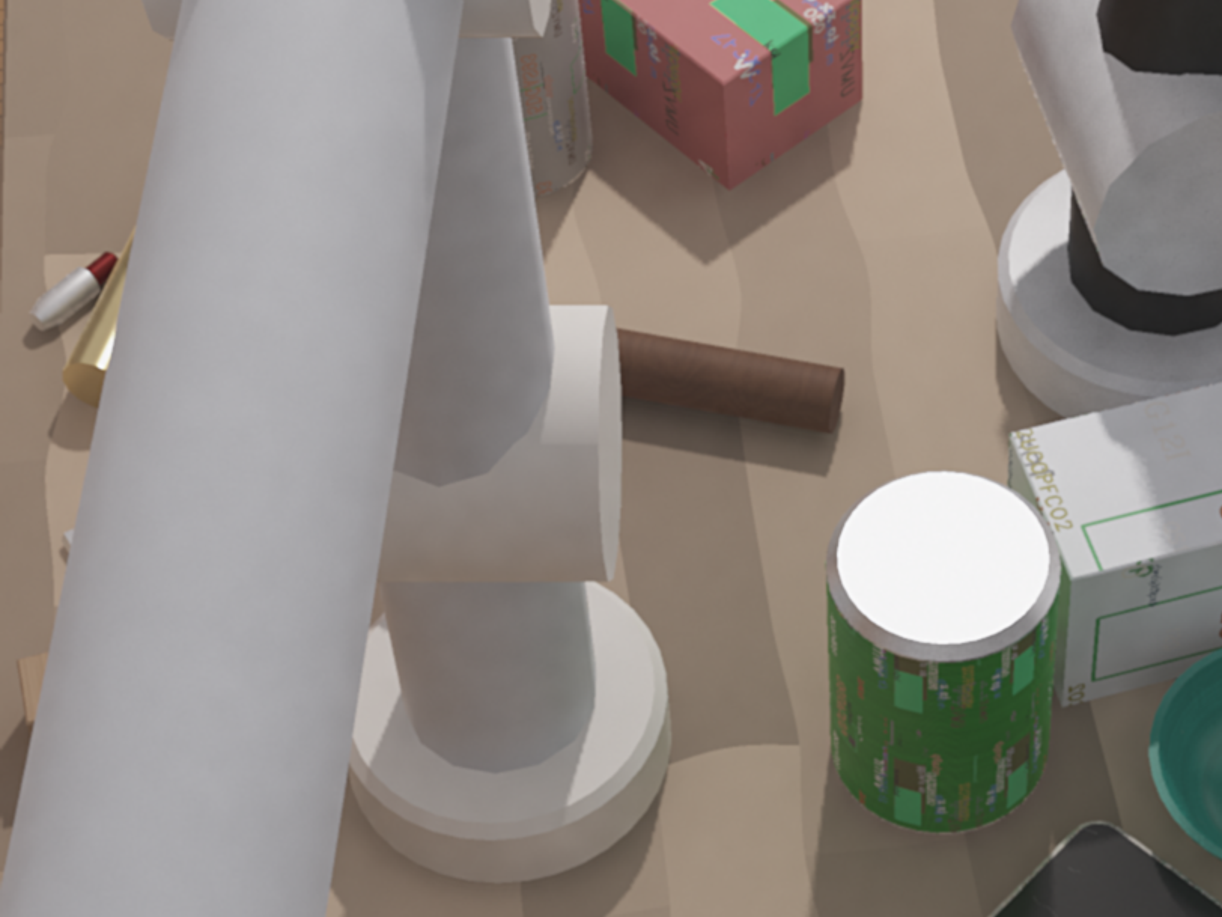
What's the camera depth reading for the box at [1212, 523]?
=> Around 107.8 centimeters.
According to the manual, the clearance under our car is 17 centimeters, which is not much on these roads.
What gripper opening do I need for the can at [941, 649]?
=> Probably around 7.2 centimeters.
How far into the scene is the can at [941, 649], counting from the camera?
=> Somewhere near 100.9 centimeters.
